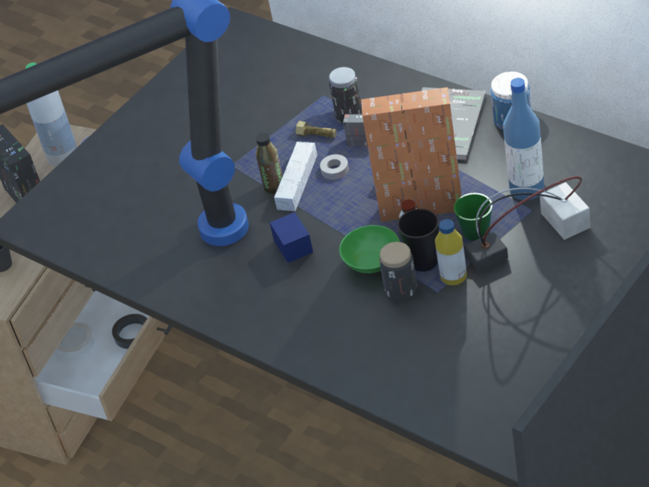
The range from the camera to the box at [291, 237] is 3.55 m.
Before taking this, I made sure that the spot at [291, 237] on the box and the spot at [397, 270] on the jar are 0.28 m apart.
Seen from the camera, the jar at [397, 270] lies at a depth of 3.37 m.
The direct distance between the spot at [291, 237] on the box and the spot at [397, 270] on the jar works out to 0.28 m.
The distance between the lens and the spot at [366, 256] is 3.53 m.
